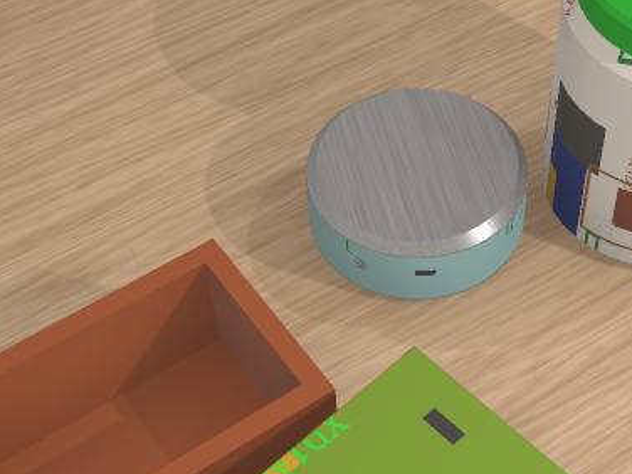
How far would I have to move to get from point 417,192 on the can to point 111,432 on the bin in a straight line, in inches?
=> 5.5 in.
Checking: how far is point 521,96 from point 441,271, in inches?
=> 4.6 in.
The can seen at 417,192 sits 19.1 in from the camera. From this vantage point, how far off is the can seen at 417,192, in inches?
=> 19.1 in.
